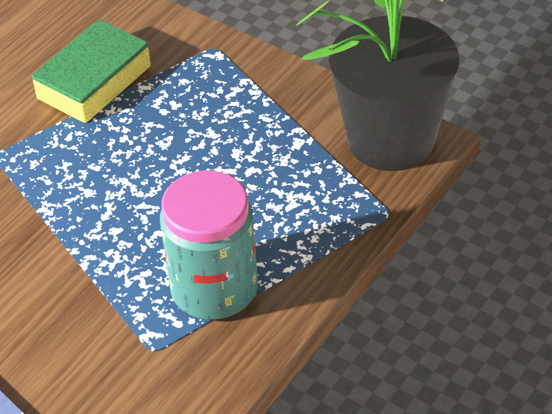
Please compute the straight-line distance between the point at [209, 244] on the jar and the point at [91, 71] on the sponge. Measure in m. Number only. 0.345
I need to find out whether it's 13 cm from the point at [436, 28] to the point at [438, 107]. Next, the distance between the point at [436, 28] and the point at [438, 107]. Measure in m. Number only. 0.087
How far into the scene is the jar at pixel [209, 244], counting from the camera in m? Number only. 1.17
